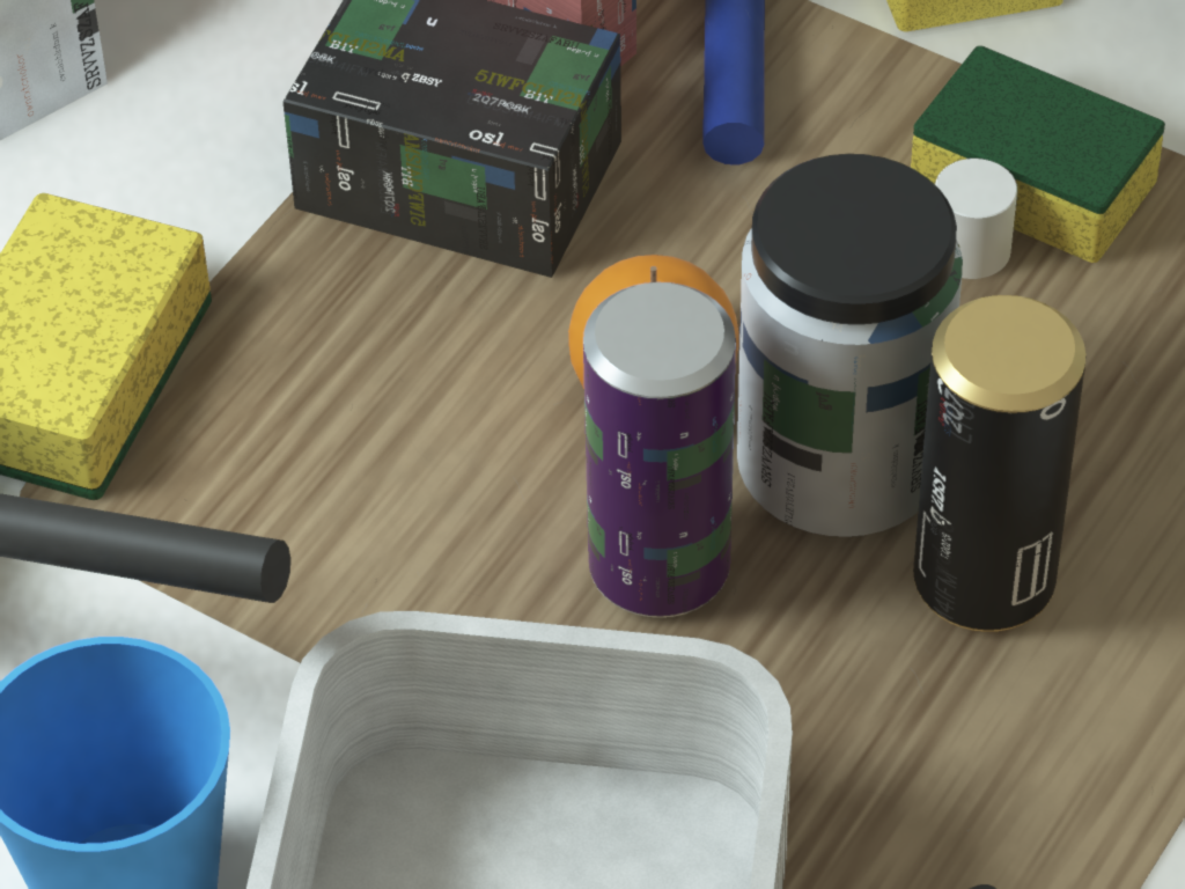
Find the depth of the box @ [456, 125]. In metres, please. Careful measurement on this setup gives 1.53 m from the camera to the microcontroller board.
1.46 m
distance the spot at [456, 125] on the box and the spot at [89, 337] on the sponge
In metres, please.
0.17 m
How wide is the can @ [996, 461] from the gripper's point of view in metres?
0.05 m
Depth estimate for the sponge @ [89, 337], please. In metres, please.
1.42 m
